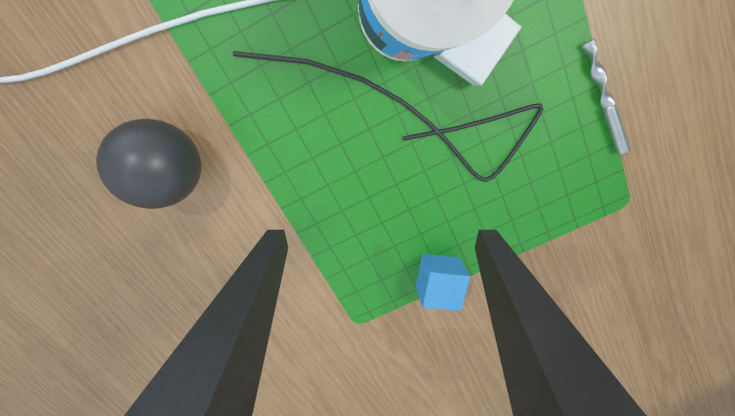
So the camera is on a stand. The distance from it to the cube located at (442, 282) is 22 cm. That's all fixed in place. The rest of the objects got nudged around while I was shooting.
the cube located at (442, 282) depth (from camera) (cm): 22
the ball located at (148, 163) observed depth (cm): 16.9
